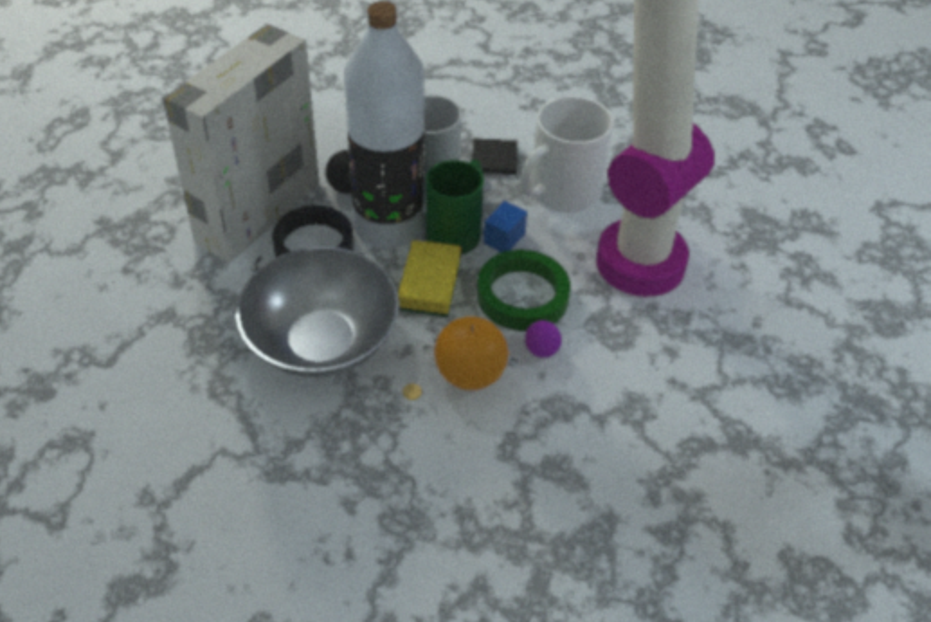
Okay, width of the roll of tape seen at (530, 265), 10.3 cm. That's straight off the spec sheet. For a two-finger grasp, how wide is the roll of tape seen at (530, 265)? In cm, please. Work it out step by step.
True size = 10.3 cm (from the question)
Answer: 10.3 cm
